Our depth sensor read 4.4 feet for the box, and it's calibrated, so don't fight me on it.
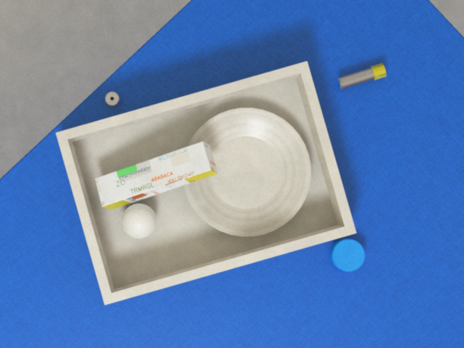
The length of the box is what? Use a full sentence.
The true length of the box, not its pixel size, is 0.5 feet.
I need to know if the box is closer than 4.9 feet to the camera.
Yes.
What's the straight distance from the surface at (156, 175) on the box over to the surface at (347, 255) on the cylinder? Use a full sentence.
The 3D distance between the surface at (156, 175) on the box and the surface at (347, 255) on the cylinder comes to 0.8 feet.
